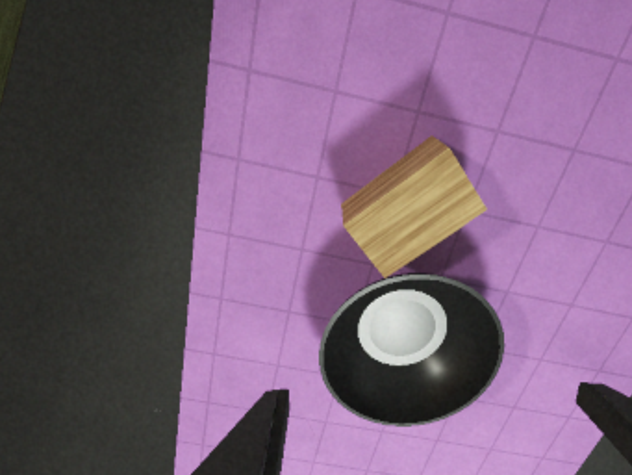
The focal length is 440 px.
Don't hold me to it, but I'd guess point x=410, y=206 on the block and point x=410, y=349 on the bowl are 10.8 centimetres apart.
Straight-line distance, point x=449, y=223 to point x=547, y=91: 9.6 centimetres.
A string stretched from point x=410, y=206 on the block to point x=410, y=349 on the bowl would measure 12.9 centimetres.
